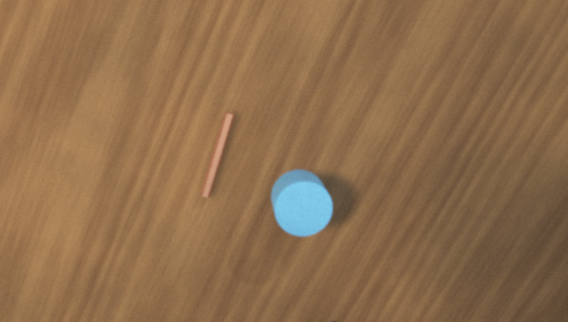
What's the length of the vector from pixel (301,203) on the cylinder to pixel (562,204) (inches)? Approx. 6.7 in
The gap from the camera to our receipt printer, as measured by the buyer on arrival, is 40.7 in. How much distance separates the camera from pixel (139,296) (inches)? Approx. 12.6 in
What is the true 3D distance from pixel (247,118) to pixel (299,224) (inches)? Approx. 2.7 in
